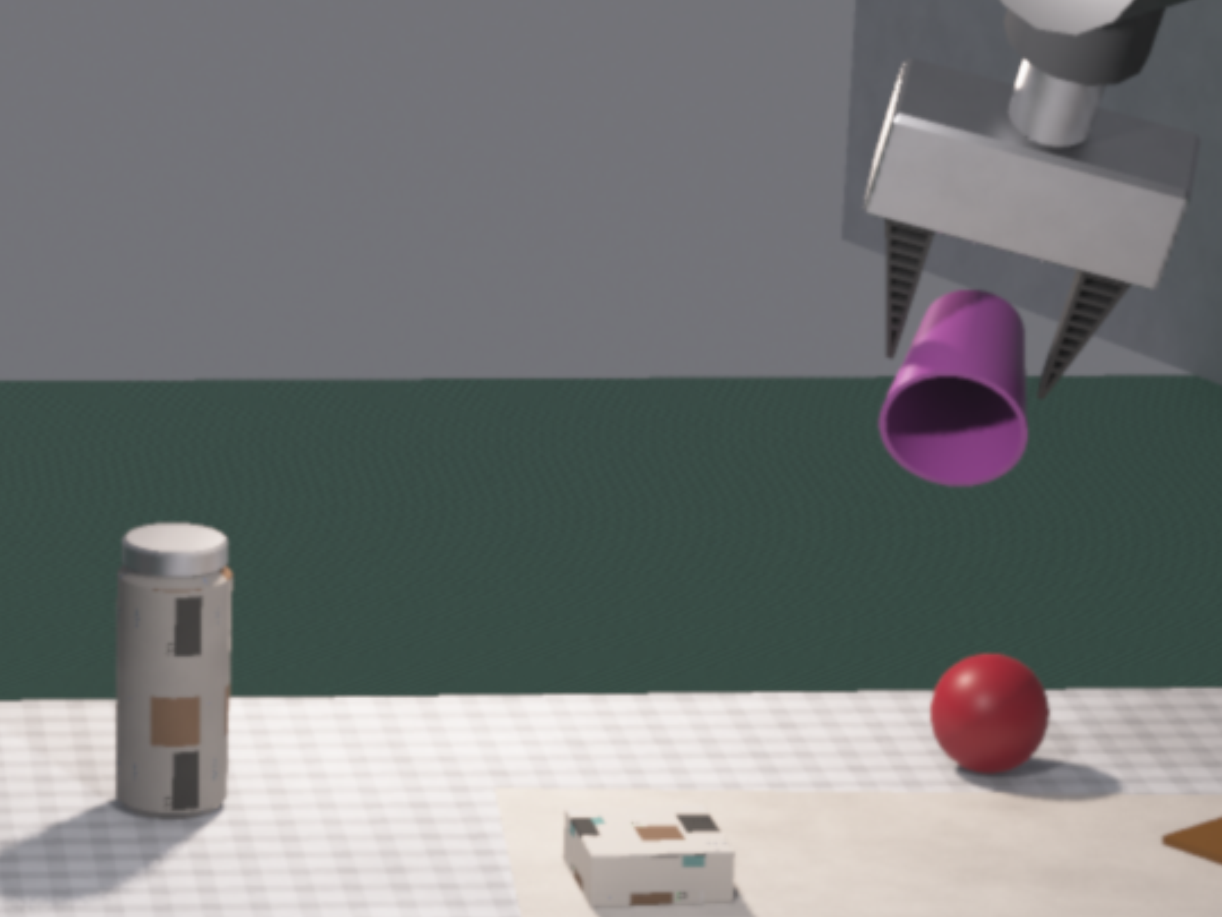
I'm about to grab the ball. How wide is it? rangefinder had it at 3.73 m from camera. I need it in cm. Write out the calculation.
Distance from the camera = 373.0 cm (given)
Edge pixels: (947, 755), (1030, 672)
Size in pixels = √((1030 - 947)² + (755 - 672)²) = 117 px
Focal length ≈ 5170 px
Physical size = distance from the camera × size in pixels / focal length = 373.0 × 117 / 5170 = 8.4 cm
